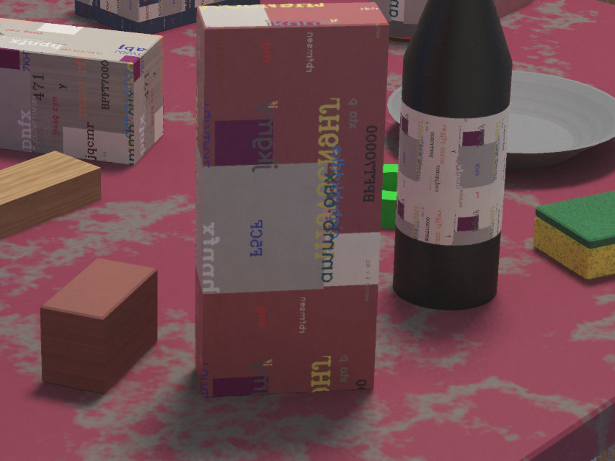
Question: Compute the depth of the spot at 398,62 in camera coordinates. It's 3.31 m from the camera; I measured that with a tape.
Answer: 3.31 m

